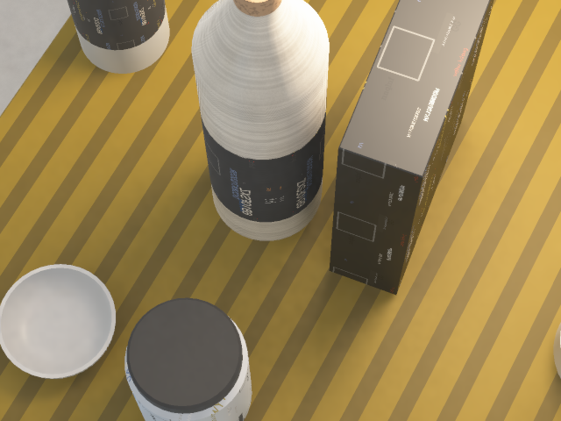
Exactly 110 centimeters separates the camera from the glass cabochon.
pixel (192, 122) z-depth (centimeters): 107.7
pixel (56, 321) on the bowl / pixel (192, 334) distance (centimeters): 16.4
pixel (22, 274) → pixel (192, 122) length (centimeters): 18.5
